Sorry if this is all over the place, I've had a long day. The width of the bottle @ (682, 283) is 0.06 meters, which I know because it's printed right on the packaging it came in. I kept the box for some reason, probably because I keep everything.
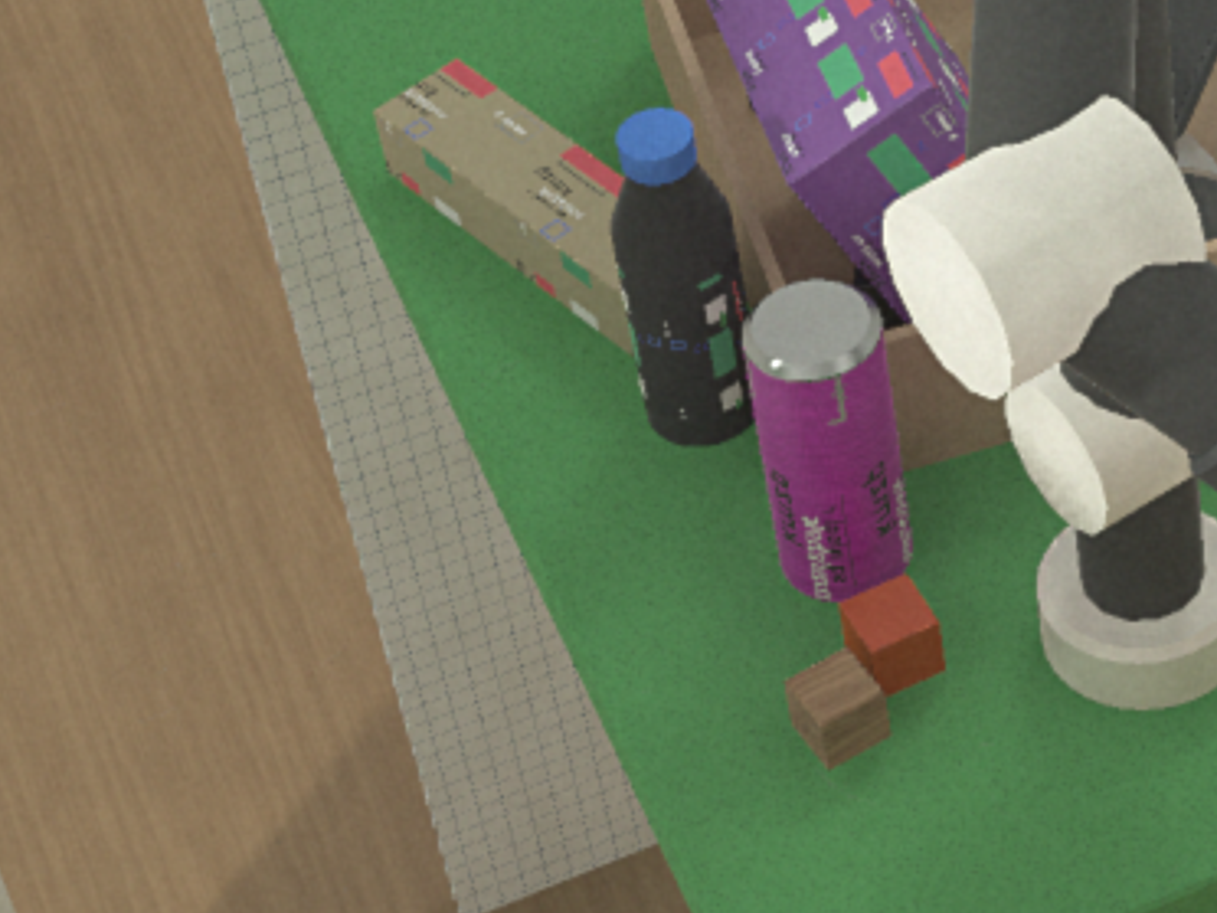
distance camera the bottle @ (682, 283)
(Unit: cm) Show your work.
Actual size ≈ 6.0 cm (given)
Edges: (621, 289), (740, 266)
Size in pixels = √((740 − 621)² + (289 − 266)²) = 121 px
Focal length ≈ 3920 px
Distance from the camera = focal length × actual size ÷ size in pixels = 3920 × 6.0 ÷ 121 = 194.4 cm
